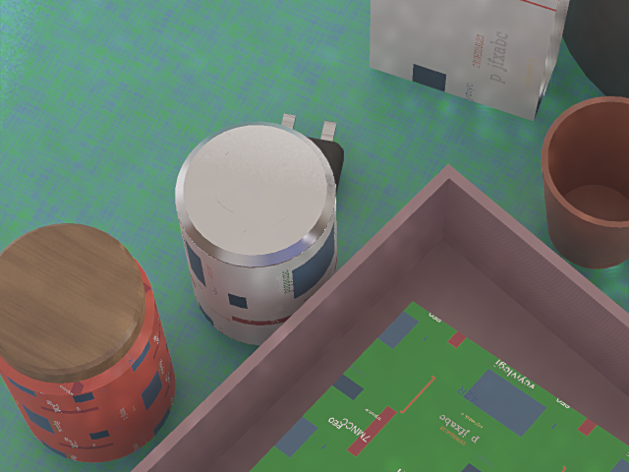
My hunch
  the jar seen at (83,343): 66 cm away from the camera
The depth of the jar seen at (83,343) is 76 cm.
